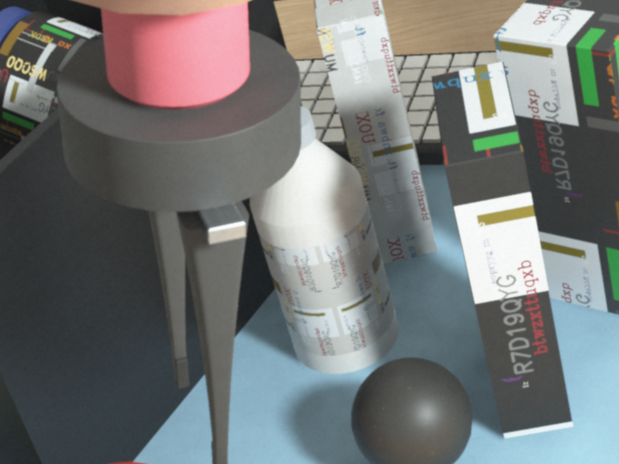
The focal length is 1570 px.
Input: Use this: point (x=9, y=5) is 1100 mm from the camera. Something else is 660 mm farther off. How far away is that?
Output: 1760 mm
